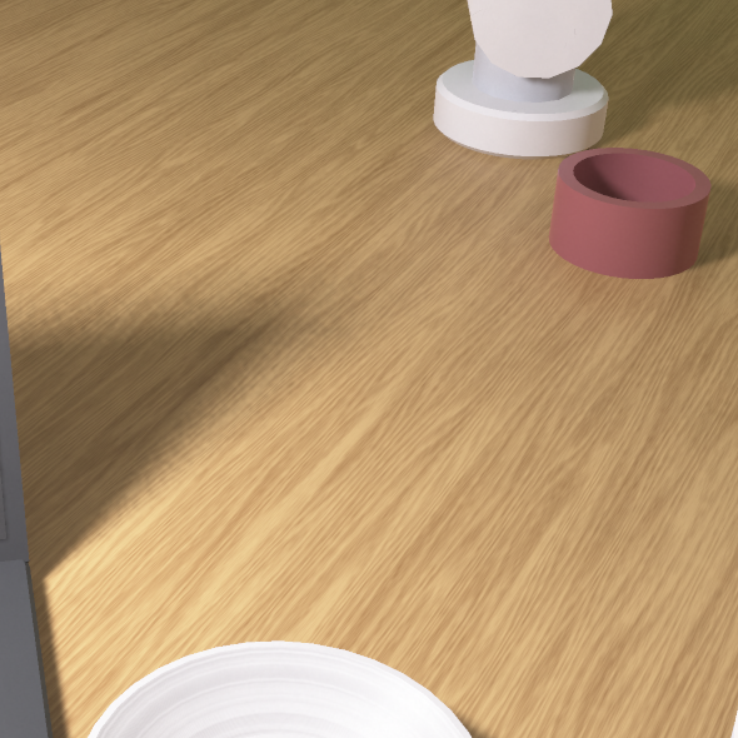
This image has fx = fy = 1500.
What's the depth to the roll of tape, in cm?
91.5
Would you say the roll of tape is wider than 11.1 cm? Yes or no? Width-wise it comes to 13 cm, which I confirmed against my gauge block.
Yes.
